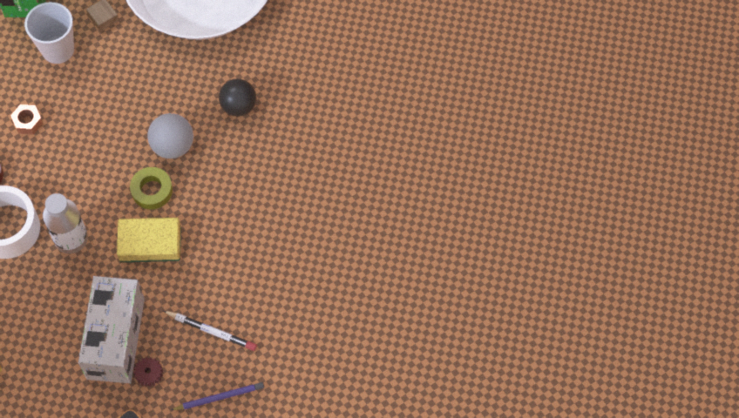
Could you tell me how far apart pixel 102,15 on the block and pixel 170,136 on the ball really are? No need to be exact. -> 0.3 meters
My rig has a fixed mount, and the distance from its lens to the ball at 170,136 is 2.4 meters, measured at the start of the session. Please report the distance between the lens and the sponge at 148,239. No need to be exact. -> 2.4 meters
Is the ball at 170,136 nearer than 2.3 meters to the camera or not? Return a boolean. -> false
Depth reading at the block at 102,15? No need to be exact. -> 2.5 meters
